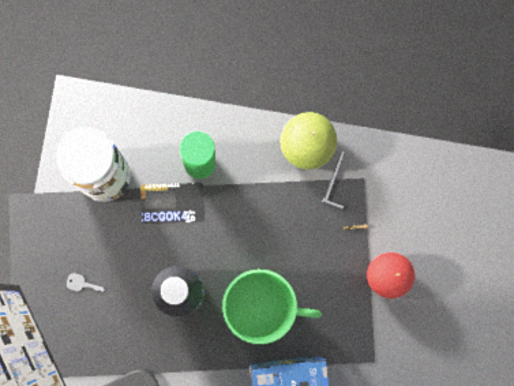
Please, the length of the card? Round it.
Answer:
About 0.08 meters.
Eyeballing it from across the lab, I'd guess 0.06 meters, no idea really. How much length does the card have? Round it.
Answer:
About 0.08 meters.
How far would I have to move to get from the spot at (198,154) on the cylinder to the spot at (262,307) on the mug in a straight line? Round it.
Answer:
About 0.22 meters.
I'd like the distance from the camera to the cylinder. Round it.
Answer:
About 0.78 meters.
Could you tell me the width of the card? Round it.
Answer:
About 0.05 meters.
